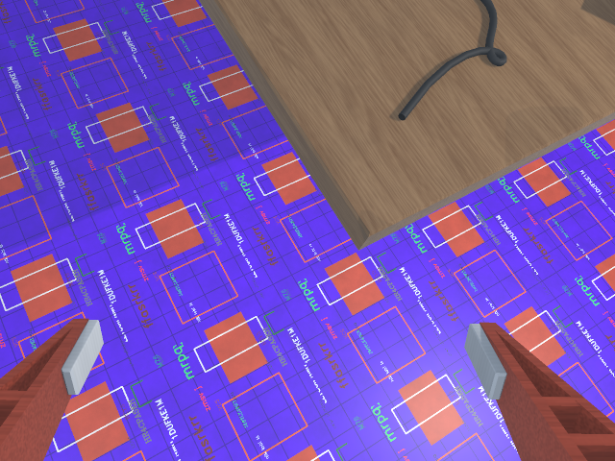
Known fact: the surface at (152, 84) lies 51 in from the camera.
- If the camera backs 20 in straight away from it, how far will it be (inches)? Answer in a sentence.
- It works out to 71 in.
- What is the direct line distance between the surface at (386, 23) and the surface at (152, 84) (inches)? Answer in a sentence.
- I get 41 in.
